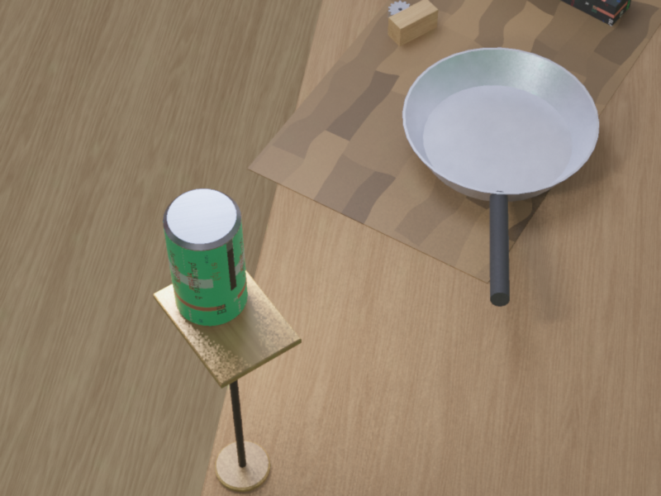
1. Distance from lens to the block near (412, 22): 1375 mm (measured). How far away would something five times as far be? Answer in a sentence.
It works out to 6875 mm.
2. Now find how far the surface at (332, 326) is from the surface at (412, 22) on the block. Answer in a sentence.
I get 342 mm.
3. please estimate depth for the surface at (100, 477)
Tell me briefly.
1865 mm.
